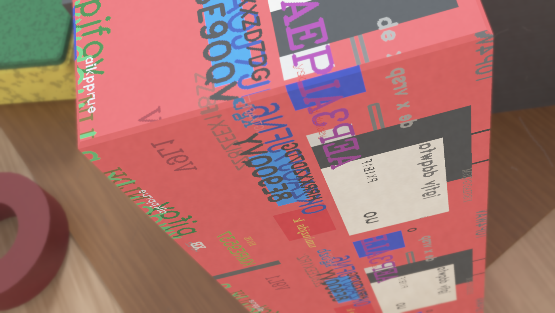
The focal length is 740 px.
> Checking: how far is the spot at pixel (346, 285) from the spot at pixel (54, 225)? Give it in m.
0.181
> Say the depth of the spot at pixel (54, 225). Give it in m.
0.343
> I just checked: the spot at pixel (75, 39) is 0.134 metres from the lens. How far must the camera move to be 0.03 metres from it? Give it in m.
0.104
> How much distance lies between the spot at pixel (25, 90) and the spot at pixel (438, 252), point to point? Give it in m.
0.263
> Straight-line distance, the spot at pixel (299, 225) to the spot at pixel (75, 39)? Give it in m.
0.065
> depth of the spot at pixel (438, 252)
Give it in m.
0.199
